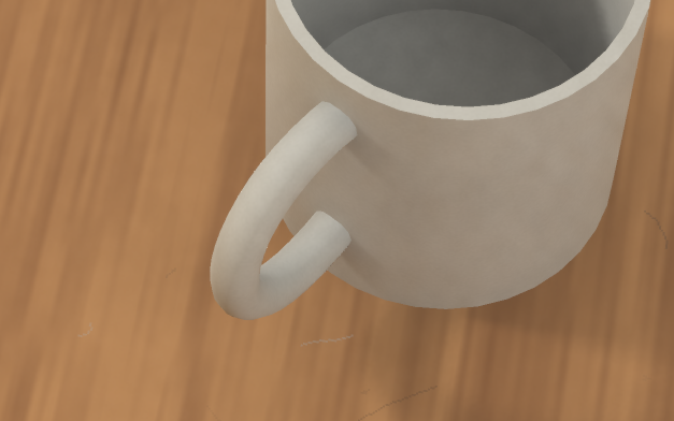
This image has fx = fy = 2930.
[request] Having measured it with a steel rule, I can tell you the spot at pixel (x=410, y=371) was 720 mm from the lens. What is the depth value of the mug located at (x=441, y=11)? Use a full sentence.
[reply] The camera is separated from the mug located at (x=441, y=11) by 766 mm.
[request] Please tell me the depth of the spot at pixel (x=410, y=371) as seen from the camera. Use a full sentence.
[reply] The spot at pixel (x=410, y=371) has a depth from the camera of 720 mm.
